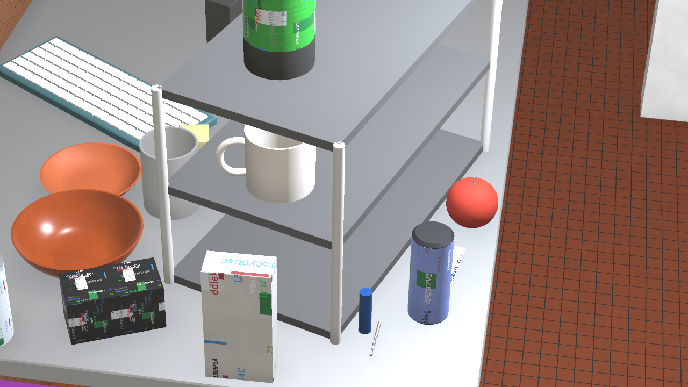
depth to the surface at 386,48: 6.4 ft
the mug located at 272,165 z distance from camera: 6.2 ft
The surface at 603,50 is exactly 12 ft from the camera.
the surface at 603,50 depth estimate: 12 ft
